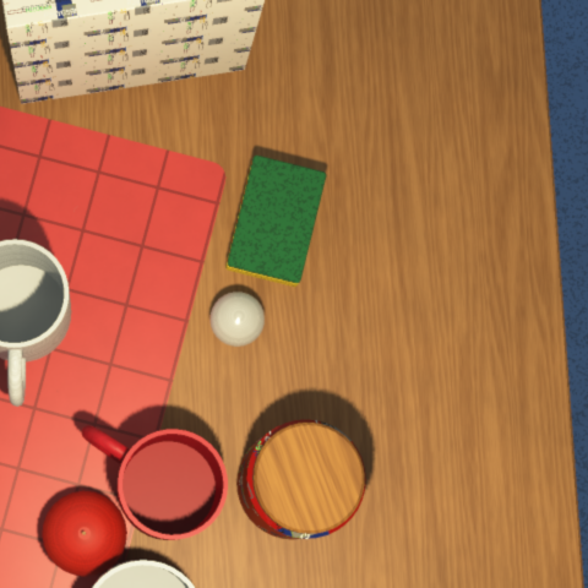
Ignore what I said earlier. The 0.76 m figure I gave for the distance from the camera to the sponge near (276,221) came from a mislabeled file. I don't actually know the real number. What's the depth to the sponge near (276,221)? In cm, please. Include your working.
Real size ≈ 8.7 cm
Edges: (261, 278), (290, 164)
Apparent size = sqrt((290 - 261)^2 + (278 - 164)^2) = 118 px
Focal length ≈ 1950 px
Depth = focal length * real size / apparent size = 1950 * 8.7 / 118 = 143.8 cm
